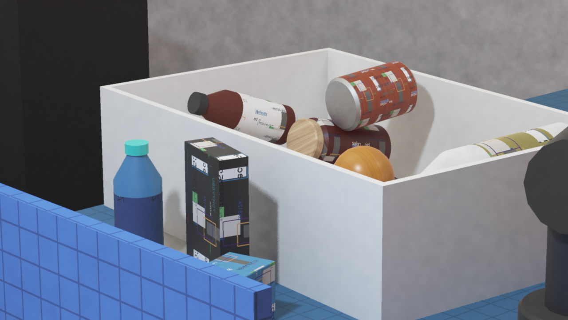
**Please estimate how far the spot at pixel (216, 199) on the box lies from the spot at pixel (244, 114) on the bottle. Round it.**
0.3 m.

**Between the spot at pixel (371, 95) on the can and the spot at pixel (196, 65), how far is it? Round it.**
3.4 m.

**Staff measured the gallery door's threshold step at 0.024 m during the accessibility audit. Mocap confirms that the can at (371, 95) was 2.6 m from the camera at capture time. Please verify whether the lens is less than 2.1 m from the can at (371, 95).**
No.

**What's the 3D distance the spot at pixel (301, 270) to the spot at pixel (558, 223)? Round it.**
0.4 m.

